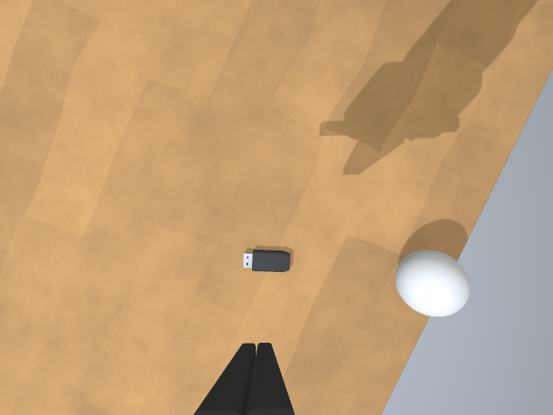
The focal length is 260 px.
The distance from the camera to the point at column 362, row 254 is 10 in.
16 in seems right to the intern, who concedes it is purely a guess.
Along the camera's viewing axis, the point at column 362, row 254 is 10 in out.
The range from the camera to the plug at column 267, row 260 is 9.6 in.
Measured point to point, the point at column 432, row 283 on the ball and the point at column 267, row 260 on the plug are 5.5 in apart.
